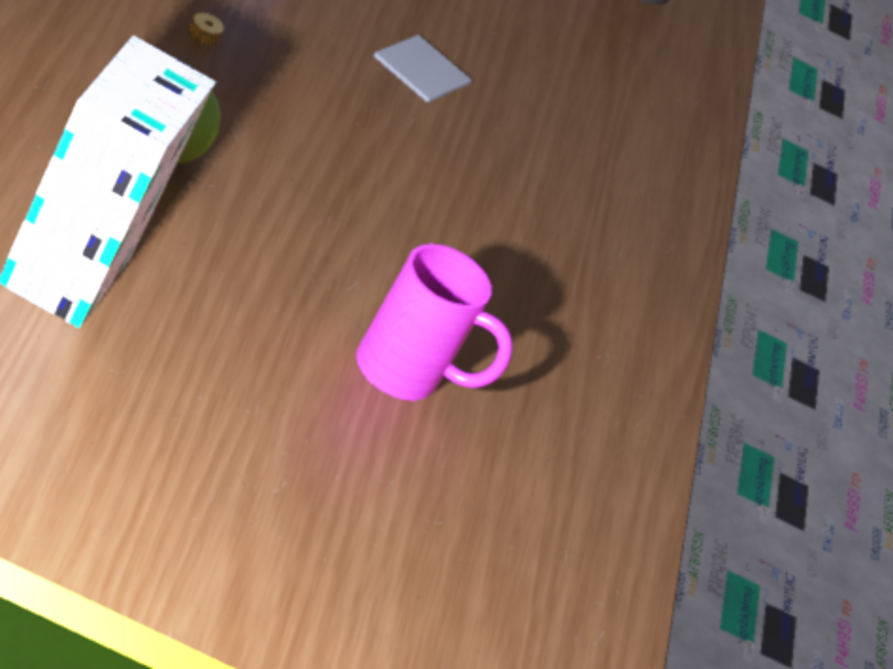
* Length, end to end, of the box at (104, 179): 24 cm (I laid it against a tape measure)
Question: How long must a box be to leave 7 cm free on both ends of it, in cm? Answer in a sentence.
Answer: That would be 38 cm.

